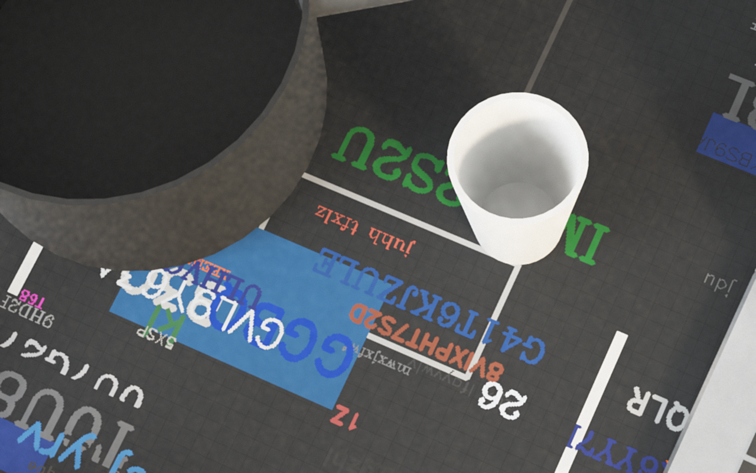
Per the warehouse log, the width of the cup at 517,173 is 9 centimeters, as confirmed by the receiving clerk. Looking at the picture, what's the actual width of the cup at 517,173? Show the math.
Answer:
True size = 9.0 cm (given)
Answer: 9.0 cm
